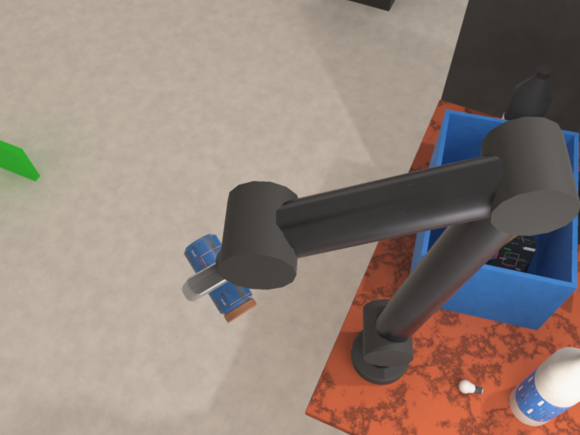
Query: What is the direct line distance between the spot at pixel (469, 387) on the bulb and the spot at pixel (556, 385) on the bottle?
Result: ~0.23 metres.
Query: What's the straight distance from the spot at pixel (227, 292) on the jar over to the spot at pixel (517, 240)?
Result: ~0.724 metres.
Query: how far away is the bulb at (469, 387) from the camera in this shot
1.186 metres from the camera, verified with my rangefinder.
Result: 1.186 metres.
